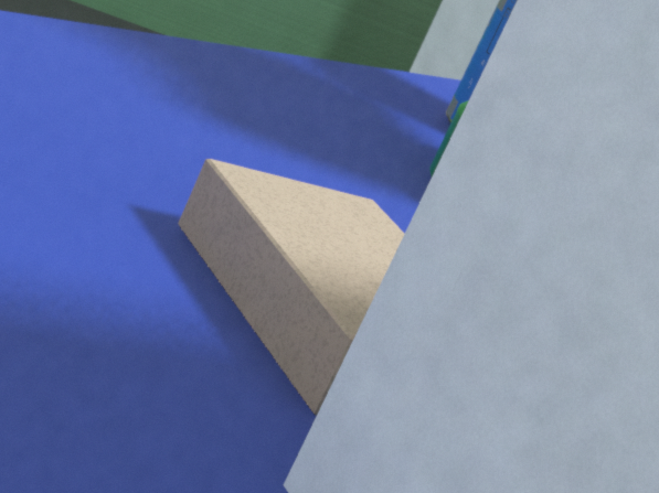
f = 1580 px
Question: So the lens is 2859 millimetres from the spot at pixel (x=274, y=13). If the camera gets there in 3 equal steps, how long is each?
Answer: 953 millimetres.

